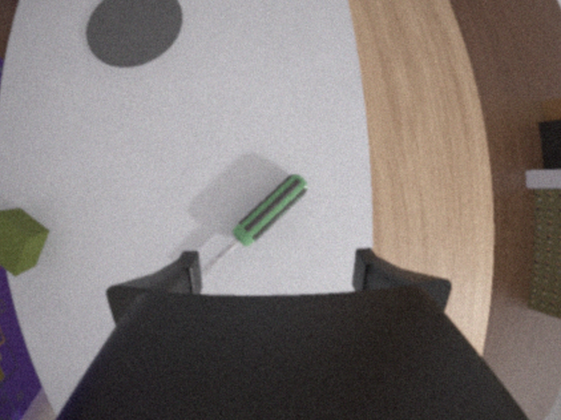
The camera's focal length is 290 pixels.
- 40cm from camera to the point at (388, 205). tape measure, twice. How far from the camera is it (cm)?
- 40cm
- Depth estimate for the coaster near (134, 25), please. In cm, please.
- 27.7cm
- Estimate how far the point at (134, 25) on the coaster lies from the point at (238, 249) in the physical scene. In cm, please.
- 30.7cm
